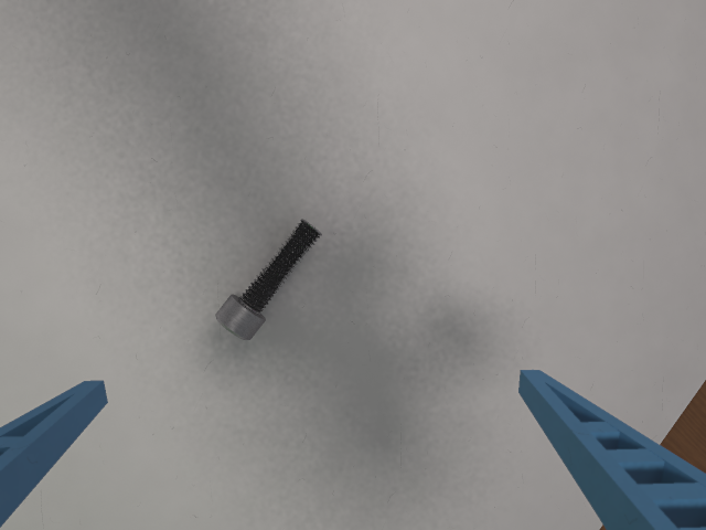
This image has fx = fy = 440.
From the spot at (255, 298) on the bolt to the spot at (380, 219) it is 0.12 meters.
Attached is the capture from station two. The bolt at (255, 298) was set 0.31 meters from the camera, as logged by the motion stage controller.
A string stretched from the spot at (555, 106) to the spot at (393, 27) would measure 0.16 meters.
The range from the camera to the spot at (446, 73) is 0.35 meters.
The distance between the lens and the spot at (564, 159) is 0.38 meters.
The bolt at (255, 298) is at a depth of 0.31 meters.
